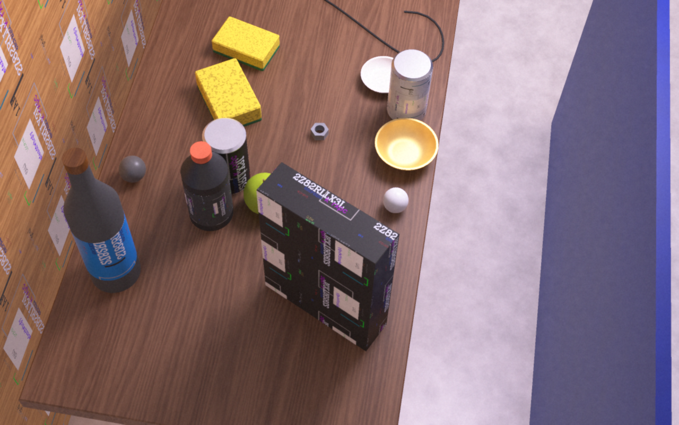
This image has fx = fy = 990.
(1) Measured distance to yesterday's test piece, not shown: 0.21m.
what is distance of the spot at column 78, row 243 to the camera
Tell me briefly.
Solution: About 1.37m from the camera.
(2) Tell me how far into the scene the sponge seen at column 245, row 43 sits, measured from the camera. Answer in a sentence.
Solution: I'd say 1.7m.
